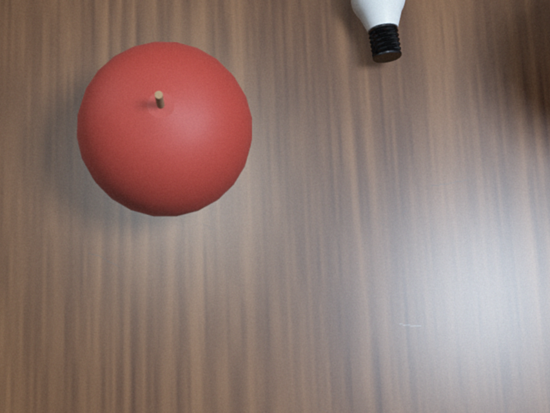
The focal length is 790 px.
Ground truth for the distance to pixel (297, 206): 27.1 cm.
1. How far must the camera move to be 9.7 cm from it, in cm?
17.4
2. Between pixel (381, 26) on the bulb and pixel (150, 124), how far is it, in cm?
9.5
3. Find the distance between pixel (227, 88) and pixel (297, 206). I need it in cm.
5.6
